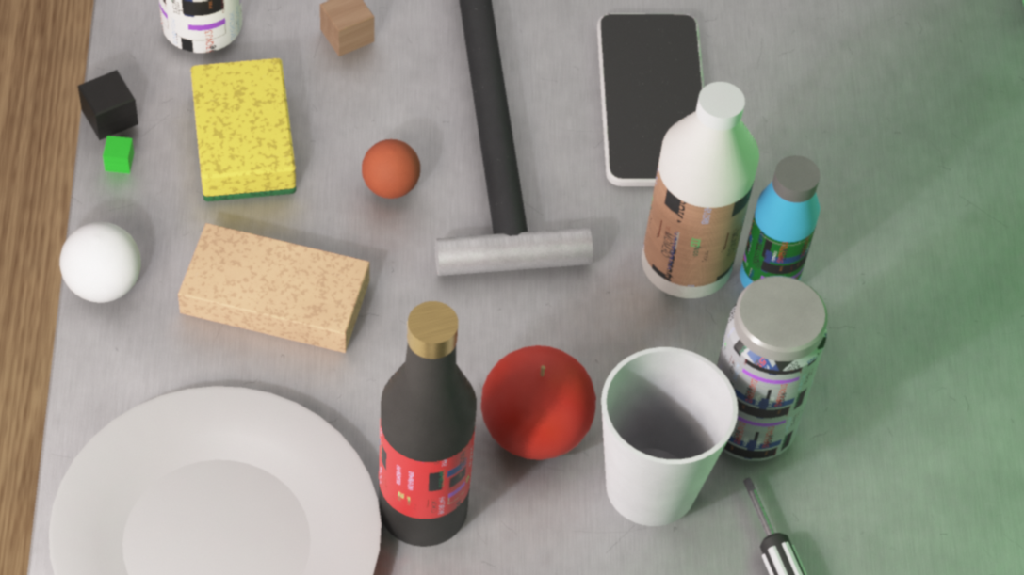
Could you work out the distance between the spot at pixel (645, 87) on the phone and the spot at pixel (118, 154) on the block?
About 0.4 m.
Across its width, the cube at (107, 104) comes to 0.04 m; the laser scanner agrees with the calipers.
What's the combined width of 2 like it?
It works out to 0.08 m.
